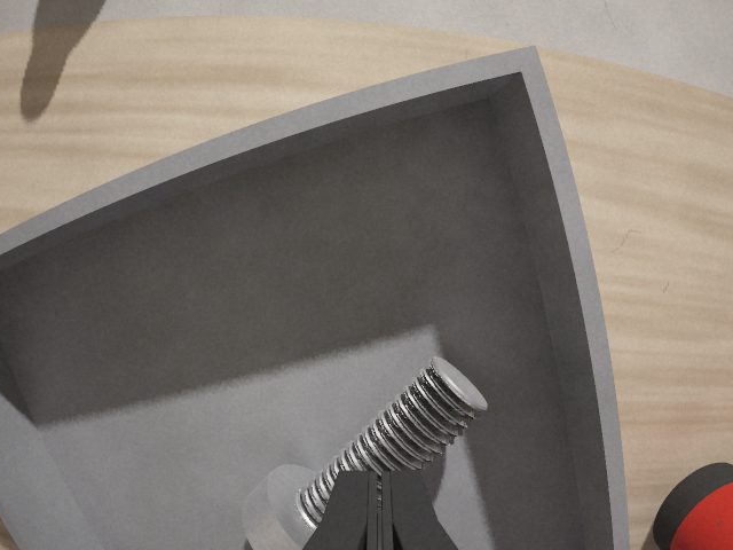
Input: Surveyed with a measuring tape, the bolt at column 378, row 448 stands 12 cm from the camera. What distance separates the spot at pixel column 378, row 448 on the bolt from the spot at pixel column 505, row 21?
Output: 12.1 cm
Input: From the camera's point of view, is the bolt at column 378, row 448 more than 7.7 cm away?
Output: yep
